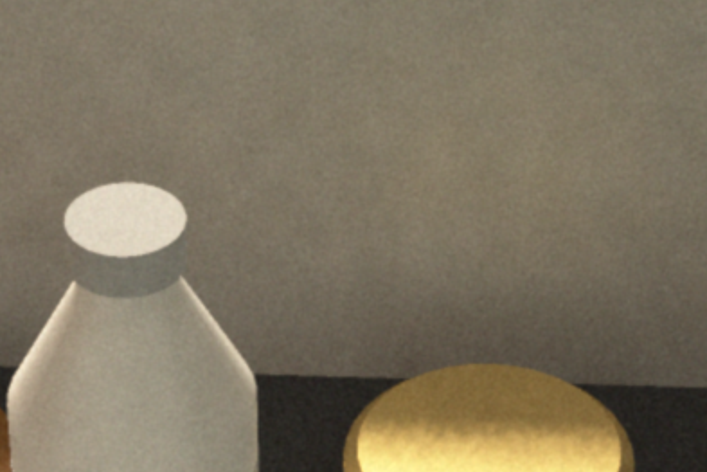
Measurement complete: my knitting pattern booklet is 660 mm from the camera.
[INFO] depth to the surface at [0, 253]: 1112 mm
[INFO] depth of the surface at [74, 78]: 1070 mm
